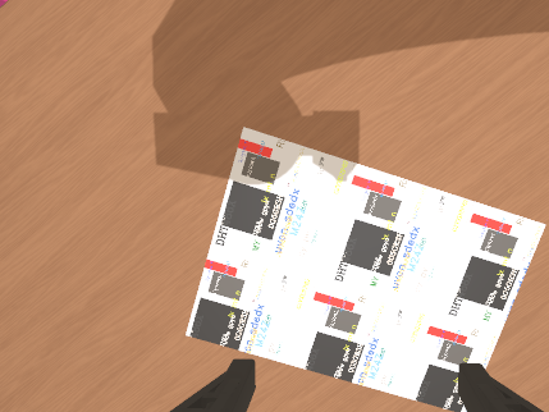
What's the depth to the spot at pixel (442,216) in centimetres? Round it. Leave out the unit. 40
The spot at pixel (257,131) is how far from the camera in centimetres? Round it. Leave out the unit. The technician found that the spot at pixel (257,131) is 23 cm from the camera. 23
